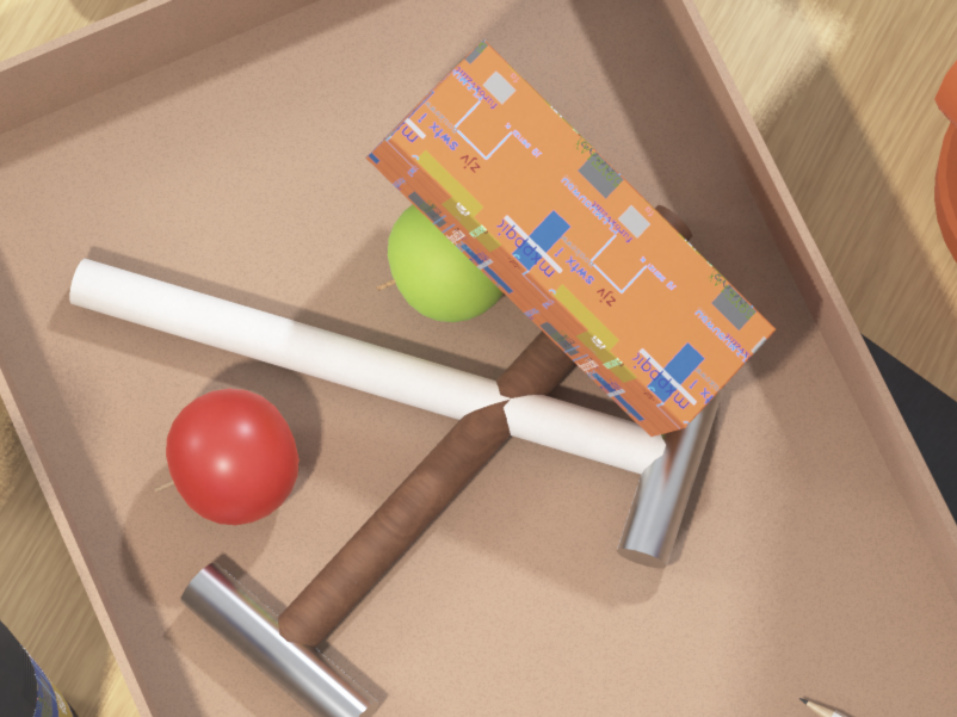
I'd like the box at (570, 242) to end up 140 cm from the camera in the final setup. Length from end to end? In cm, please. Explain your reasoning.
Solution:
Depth ≈ 168.4 cm
Edge pixels: (423, 97), (721, 388)
Span in pixels = √((721 - 423)² + (388 - 97)²) = 417 px
Focal length ≈ 3460 px
Real span = depth × span in pixels / focal length = 168.4 × 417 / 3460 = 20.3 cm
